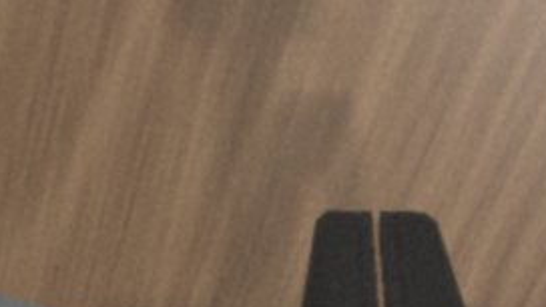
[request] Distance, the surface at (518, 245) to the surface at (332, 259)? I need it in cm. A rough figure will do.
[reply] 20 cm
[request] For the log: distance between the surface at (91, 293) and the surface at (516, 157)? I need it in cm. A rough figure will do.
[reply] Looks like 16 cm.
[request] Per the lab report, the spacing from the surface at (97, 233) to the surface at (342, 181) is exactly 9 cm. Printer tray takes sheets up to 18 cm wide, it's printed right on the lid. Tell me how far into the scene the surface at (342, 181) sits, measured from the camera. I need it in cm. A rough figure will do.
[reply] It's 29 cm away.
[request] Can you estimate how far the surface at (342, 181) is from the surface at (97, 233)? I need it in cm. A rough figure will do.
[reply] 9 cm
